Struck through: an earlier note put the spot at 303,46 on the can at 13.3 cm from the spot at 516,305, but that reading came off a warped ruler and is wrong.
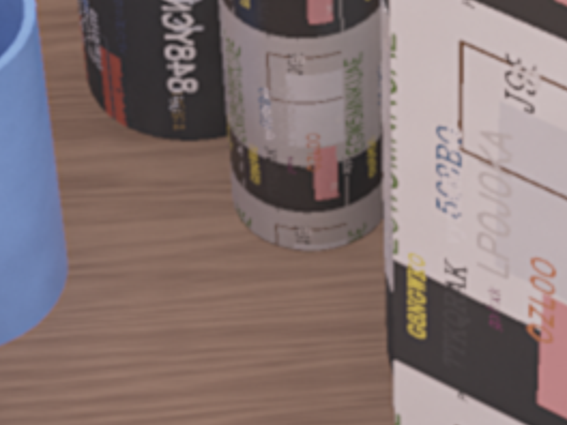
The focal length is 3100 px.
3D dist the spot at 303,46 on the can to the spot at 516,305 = 18.3 cm
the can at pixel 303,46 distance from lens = 93.9 cm
